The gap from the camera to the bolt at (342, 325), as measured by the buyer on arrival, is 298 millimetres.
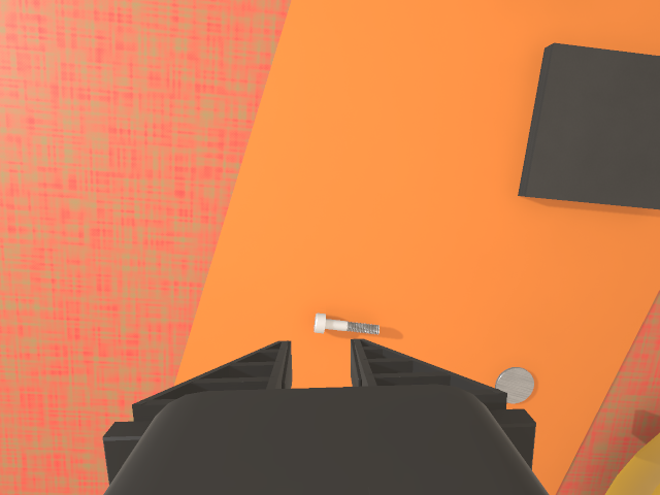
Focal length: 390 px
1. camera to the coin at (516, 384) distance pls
approximately 324 millimetres
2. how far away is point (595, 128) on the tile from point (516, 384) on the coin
approximately 205 millimetres
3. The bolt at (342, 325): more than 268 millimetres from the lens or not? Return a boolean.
true
